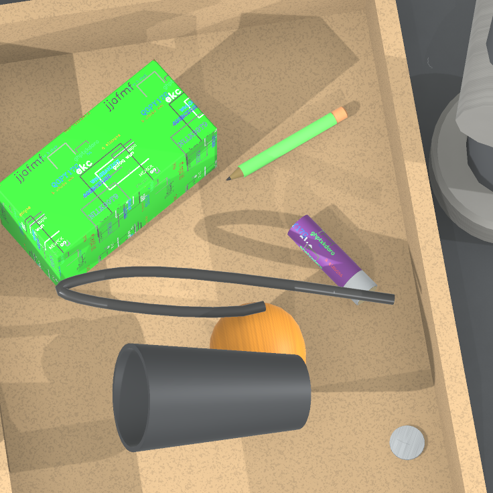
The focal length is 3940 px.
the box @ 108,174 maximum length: 0.5 ft
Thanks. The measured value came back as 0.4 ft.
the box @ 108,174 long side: 0.4 ft
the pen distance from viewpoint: 7 ft
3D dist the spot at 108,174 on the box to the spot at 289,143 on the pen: 0.4 ft
